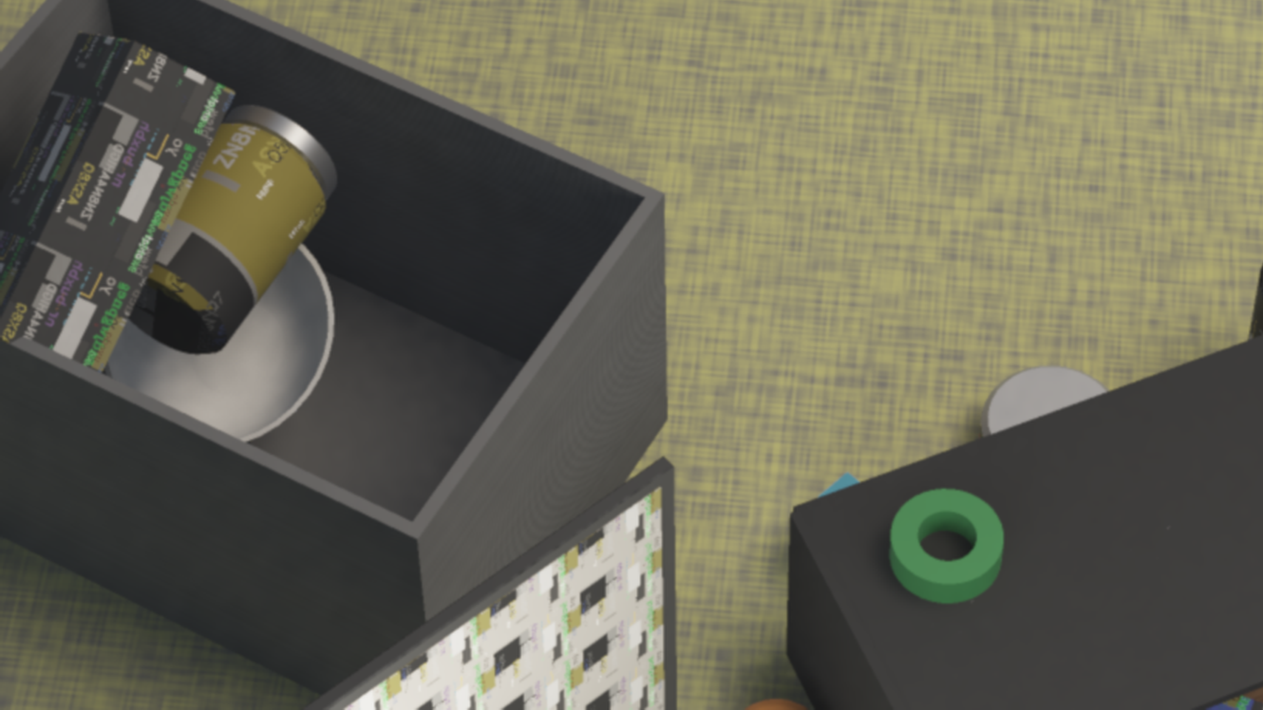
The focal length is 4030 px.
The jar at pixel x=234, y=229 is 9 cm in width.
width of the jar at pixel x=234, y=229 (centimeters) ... 9
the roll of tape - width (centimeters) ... 8
